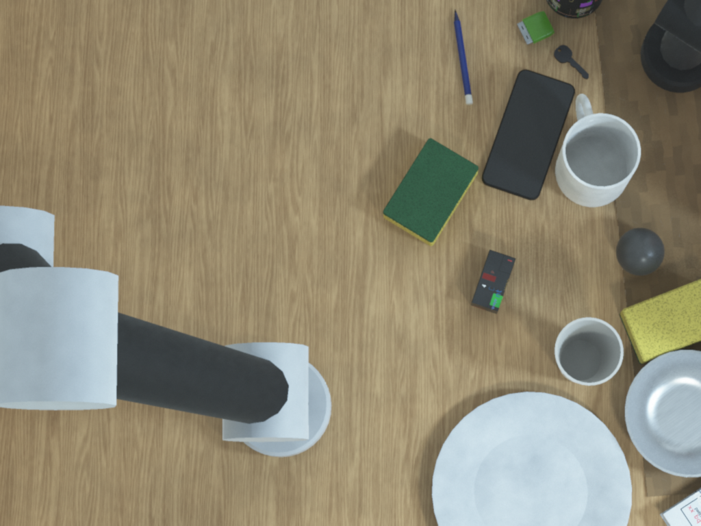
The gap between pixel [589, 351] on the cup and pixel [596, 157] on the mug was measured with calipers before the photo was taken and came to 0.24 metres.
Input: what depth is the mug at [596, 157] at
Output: Approx. 1.98 metres
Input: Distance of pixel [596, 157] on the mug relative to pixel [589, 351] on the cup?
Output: 0.24 metres
